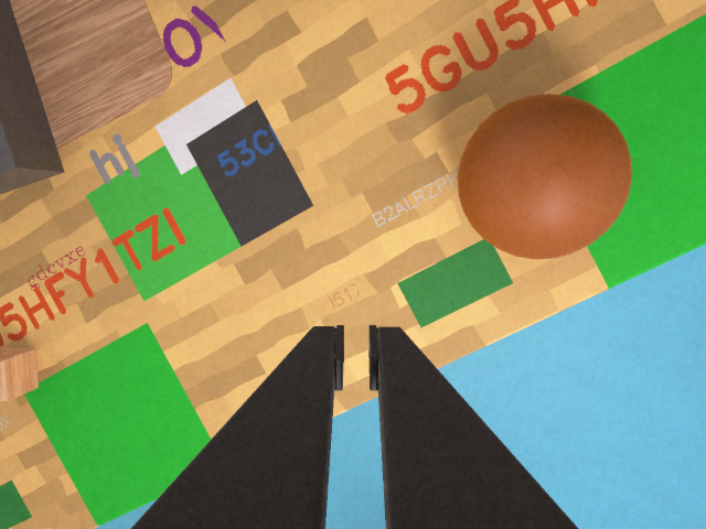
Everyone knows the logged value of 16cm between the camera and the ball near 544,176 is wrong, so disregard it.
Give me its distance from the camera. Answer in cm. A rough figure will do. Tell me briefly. Roughly 19cm.
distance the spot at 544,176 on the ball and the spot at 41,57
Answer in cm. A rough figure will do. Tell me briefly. They're about 30cm apart.
